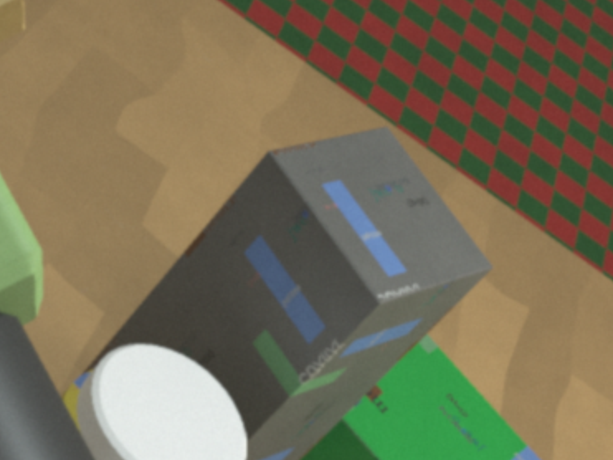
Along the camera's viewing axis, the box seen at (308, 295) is 71 cm out.
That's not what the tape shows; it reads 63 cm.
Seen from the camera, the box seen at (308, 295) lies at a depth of 63 cm.
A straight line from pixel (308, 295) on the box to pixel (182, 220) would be 25 cm long.
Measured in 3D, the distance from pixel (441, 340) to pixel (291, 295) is 30 cm.
